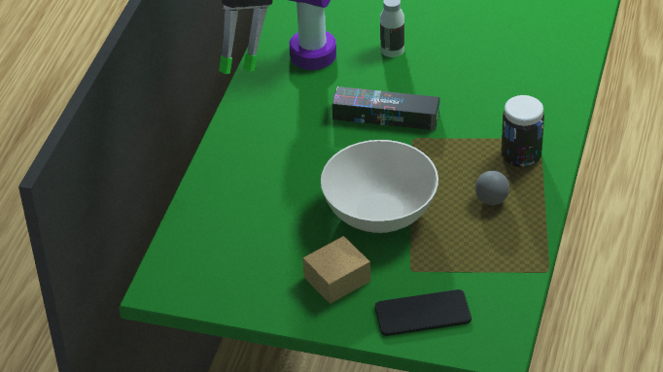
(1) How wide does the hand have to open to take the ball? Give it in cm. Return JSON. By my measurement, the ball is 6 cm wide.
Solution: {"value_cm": 6}
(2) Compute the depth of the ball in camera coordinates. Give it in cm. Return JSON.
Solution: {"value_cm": 310}
